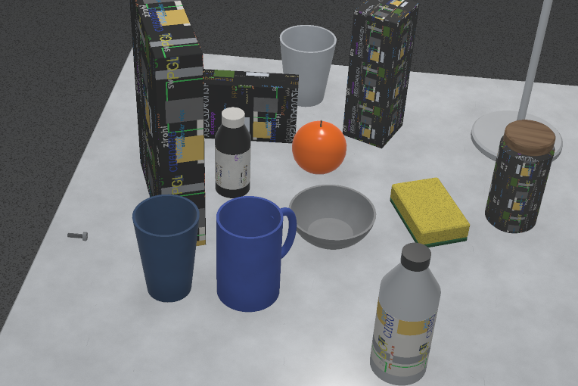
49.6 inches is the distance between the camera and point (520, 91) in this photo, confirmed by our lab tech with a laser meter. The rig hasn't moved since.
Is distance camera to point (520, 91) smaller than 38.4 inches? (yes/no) No.
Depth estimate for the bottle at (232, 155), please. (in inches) Around 40.1 inches.
